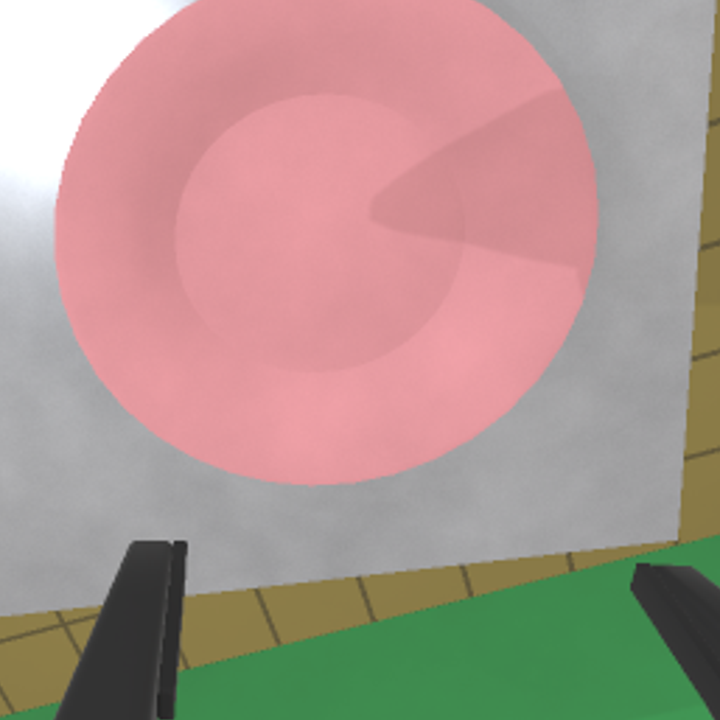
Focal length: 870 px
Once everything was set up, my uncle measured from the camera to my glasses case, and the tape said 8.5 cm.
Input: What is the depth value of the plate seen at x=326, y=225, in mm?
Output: About 275 mm
